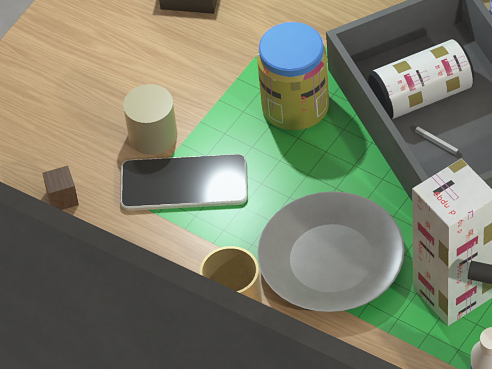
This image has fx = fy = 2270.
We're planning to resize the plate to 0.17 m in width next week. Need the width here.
0.18 m
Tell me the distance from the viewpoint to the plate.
2.75 m
